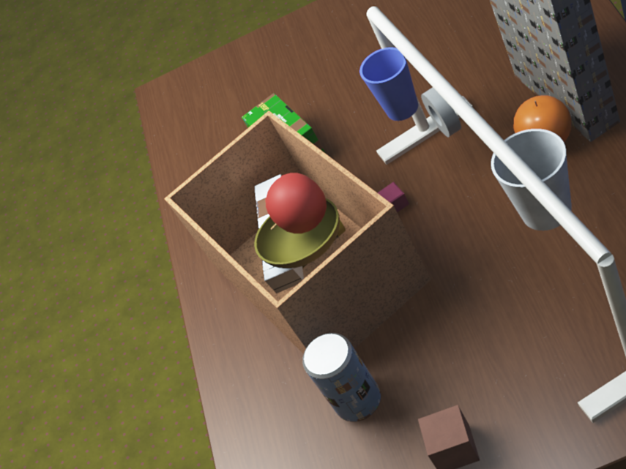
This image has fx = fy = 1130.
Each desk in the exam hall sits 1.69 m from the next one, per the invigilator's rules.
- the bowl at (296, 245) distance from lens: 1.56 m.
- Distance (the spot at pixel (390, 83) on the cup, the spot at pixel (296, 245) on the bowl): 0.26 m.
